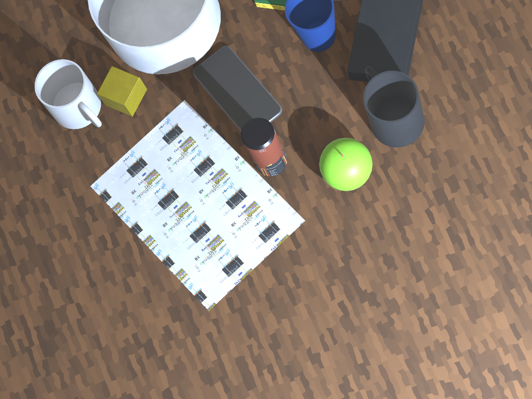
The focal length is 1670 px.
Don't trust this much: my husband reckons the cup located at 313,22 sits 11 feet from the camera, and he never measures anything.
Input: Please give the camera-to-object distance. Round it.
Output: 9 feet
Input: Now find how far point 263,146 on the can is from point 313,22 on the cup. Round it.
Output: 1 foot
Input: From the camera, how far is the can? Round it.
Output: 8 feet
